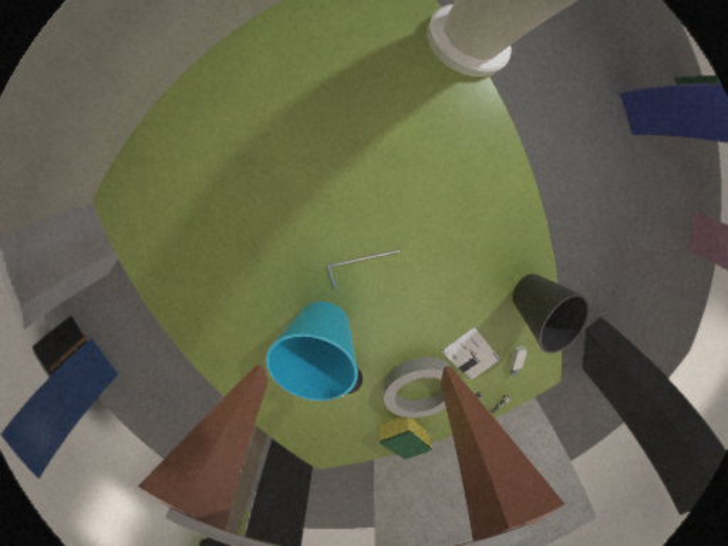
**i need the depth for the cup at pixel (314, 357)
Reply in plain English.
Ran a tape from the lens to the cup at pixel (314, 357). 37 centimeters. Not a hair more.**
Based on your figure, 37 centimeters.

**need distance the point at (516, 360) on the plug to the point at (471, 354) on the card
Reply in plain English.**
I get 10 centimeters.

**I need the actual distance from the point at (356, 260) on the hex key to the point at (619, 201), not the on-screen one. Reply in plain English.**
Straight line: 215 centimeters.

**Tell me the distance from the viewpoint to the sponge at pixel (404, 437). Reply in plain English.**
It's 43.4 centimeters away.

